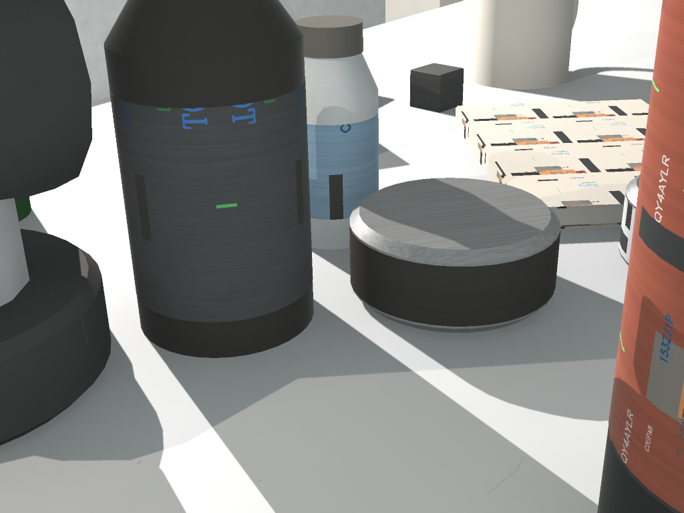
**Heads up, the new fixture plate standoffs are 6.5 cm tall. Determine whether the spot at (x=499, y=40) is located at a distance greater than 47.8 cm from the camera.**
Yes.

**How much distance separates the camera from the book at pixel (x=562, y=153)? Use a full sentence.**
The distance from the camera to the book at pixel (x=562, y=153) is 49.6 cm.

